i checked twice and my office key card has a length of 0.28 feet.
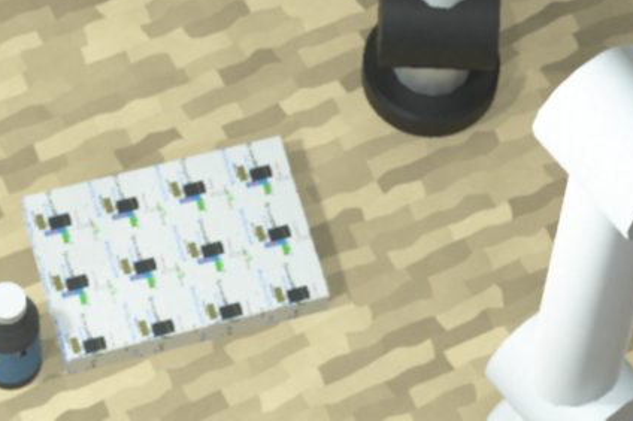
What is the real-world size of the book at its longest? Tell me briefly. It's about 0.7 feet long.
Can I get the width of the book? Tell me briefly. I'd say 0.5 feet.
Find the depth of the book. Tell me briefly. It's roughly 10.7 feet from the lens.
